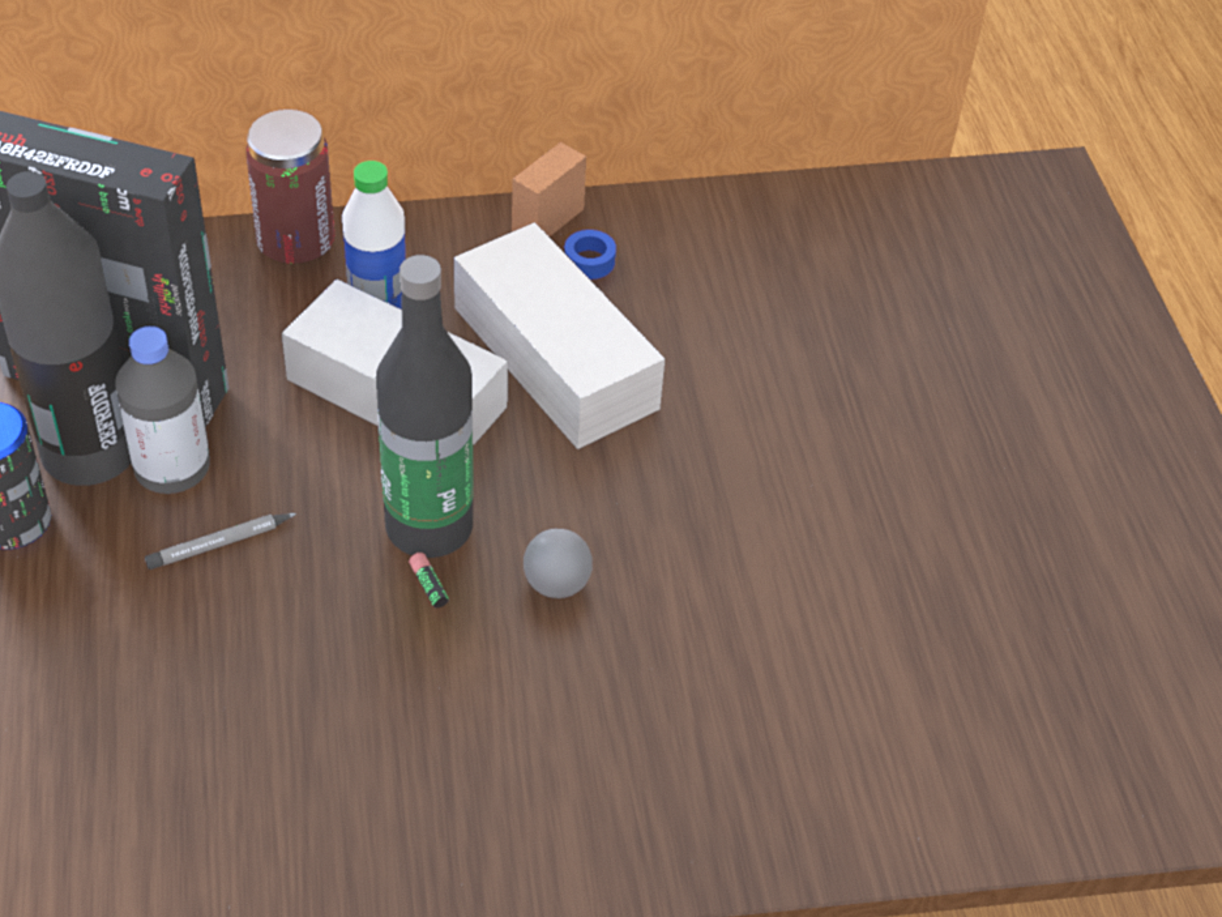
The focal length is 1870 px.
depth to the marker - 1.58 metres
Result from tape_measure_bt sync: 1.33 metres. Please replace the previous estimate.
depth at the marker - 1.33 metres
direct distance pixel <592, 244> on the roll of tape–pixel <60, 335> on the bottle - 0.47 metres
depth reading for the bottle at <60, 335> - 1.26 metres
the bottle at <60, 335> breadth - 0.07 metres
